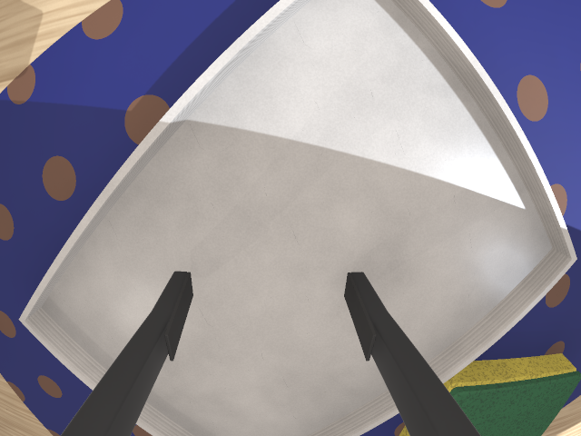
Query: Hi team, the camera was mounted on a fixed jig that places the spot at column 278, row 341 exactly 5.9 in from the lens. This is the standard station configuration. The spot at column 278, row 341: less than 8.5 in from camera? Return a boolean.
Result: True
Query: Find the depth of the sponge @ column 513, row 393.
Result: 5.4 in.
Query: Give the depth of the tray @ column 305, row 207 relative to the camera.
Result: 5.2 in.
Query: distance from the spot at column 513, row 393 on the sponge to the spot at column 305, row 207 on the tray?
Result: 6.1 in.
